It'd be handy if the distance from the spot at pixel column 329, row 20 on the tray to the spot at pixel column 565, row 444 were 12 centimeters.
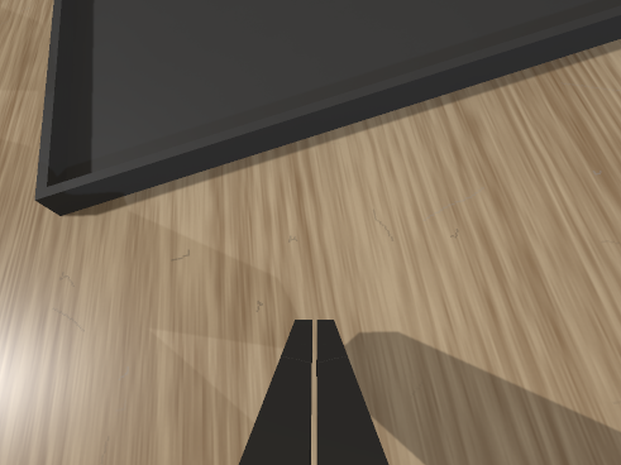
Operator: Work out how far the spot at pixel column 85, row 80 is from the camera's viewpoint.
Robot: approx. 15.6 centimeters
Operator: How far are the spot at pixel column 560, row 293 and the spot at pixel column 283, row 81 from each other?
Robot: approx. 10.6 centimeters
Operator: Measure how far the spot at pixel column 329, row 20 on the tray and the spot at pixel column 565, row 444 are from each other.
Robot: approx. 14.6 centimeters
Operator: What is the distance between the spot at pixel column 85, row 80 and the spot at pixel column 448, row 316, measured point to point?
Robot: approx. 15.6 centimeters
